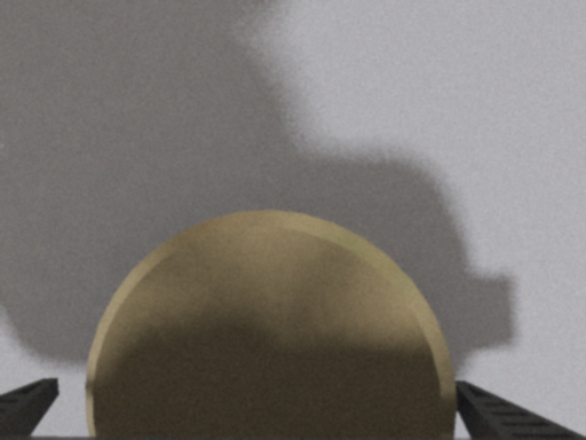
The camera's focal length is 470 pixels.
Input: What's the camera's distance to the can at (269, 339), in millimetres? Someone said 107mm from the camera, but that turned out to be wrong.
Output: 102mm
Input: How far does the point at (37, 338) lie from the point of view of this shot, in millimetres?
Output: 144mm
